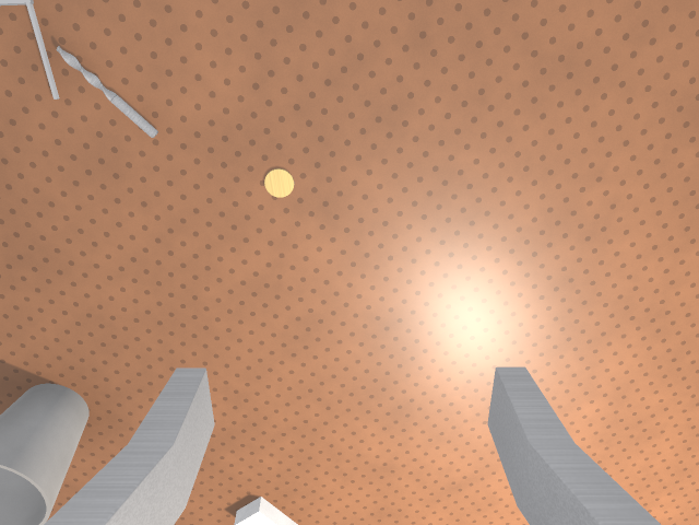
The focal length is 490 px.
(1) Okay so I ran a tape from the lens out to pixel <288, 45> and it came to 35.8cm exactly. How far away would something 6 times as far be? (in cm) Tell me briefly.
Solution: Going by the figure you gave, it's 214.8 centimeters.
